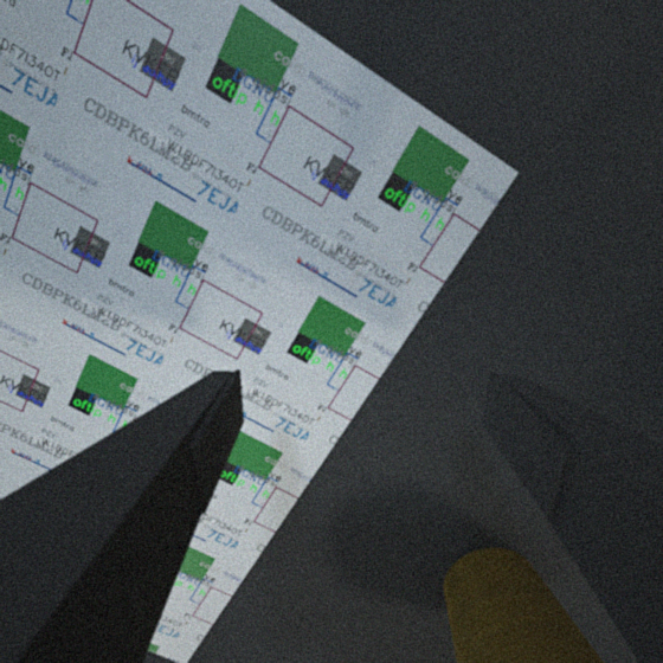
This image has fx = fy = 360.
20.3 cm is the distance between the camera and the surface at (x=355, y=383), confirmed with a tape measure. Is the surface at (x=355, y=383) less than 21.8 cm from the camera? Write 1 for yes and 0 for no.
1
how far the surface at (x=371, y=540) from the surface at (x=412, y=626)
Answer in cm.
I get 8 cm.
